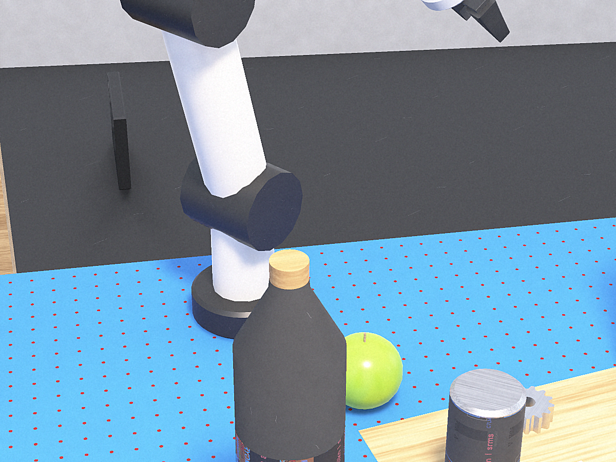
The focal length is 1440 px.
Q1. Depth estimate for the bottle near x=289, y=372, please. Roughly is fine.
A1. It's 1.07 meters away.

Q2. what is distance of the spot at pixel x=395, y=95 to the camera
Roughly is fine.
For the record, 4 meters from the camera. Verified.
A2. 4 meters from the camera.

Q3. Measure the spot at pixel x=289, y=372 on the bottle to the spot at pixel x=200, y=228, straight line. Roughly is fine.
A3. I get 2.35 meters.

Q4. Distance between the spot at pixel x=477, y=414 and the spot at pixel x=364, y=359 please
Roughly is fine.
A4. 0.18 meters

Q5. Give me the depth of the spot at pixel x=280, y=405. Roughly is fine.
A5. That's 1.08 meters.

